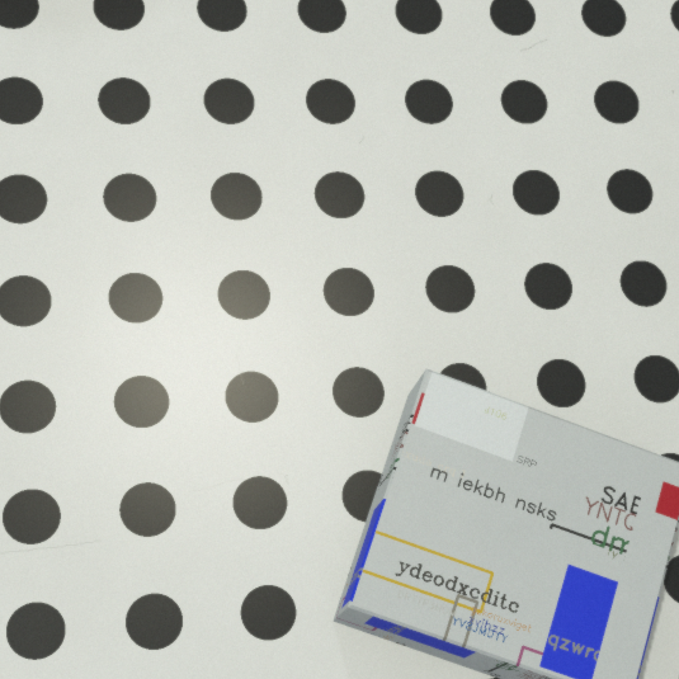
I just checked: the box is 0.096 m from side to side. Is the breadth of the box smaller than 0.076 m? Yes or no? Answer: No.
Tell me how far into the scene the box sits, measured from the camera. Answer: About 0.48 m.
